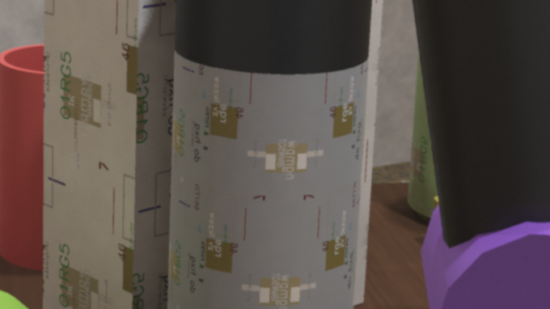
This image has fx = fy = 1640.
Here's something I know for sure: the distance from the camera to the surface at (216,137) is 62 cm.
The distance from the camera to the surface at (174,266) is 65.4 cm.
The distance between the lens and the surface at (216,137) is 62 cm.
